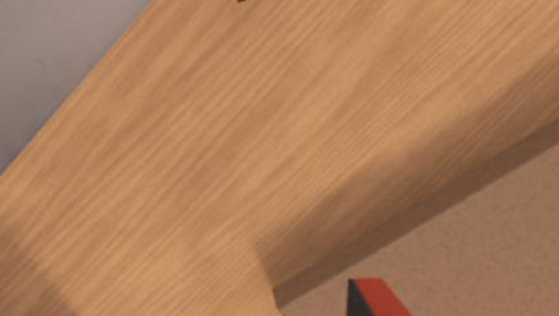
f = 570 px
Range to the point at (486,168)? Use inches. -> Its depth is about 11.1 inches.
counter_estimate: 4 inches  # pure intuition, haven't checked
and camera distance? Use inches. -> Looks like 11.1 inches.
